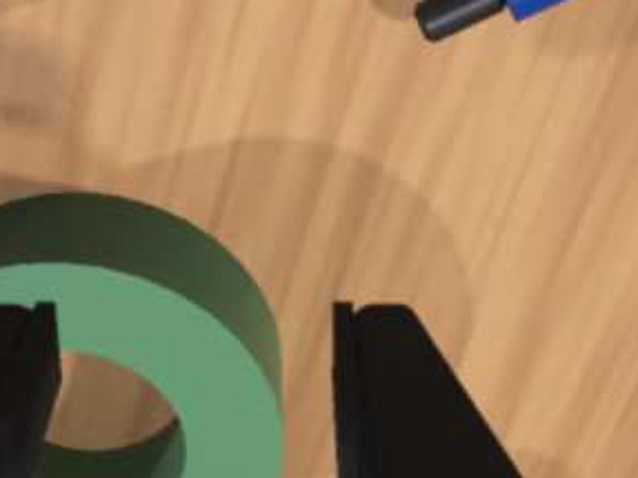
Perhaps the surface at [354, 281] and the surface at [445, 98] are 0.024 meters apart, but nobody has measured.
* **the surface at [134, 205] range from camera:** 0.16 meters.
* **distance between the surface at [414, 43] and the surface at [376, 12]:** 0.007 meters.
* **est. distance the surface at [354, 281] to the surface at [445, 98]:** 0.031 meters.
